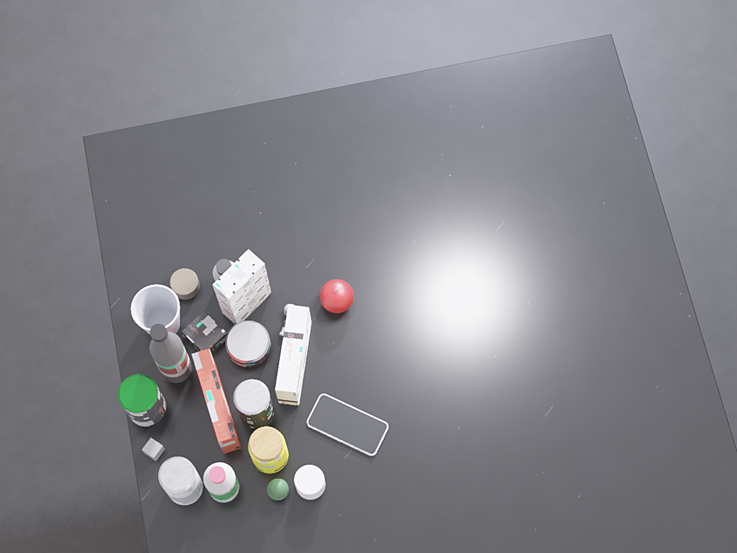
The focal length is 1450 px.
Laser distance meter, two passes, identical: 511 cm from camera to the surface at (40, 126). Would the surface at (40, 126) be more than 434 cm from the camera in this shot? yes
